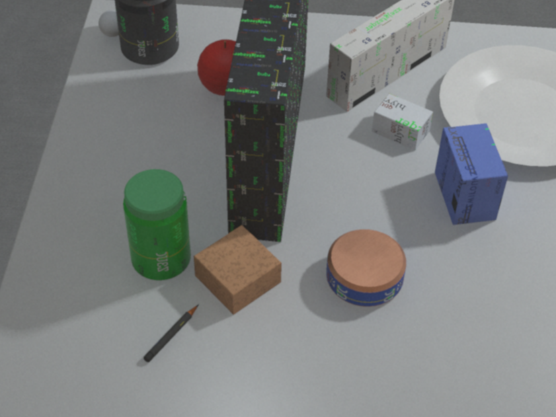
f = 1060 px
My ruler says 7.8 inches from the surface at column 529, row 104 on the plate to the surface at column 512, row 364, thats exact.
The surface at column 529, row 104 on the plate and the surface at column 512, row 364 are 7.8 inches apart.
